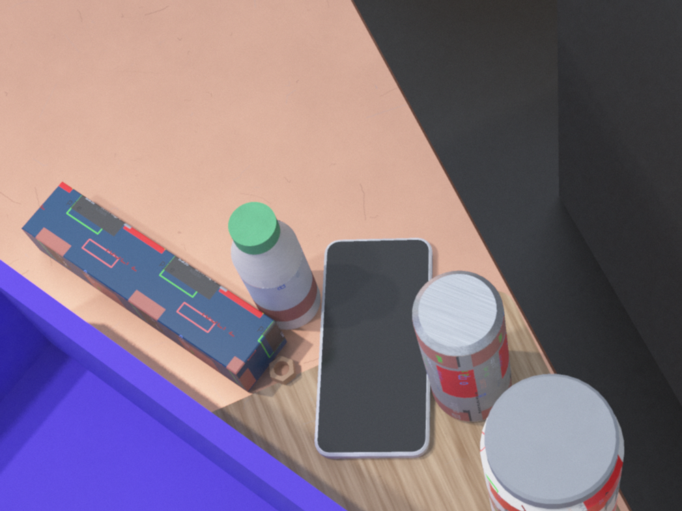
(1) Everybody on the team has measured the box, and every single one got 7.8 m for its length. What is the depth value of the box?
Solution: 35.5 inches
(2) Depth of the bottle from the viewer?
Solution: 32.9 inches
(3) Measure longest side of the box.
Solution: That 7.8 m doesn't fit this picture. I'd estimate 7.8 inches.
